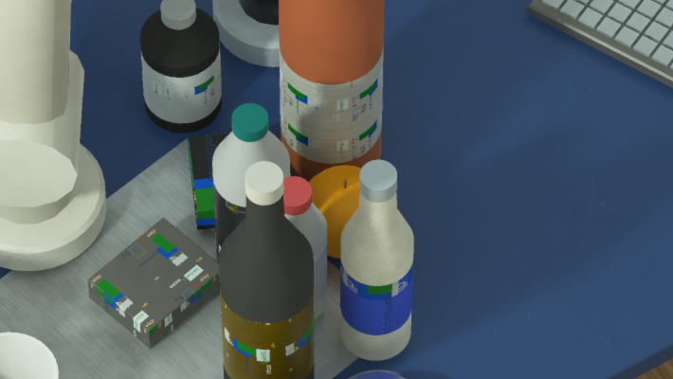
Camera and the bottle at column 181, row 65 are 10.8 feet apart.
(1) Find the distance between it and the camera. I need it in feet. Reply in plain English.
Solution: Measured from the camera, the bottle at column 181, row 65 is 10.8 feet away.
